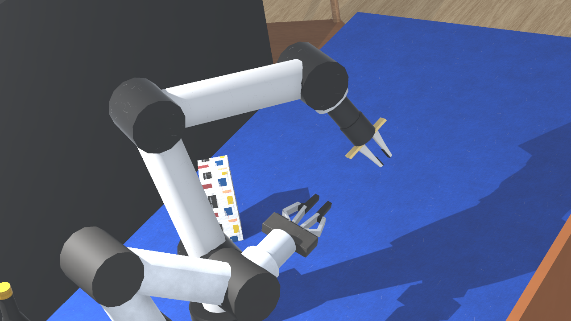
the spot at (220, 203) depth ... 2.84m.
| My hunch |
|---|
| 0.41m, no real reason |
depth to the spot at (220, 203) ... 2.84m.
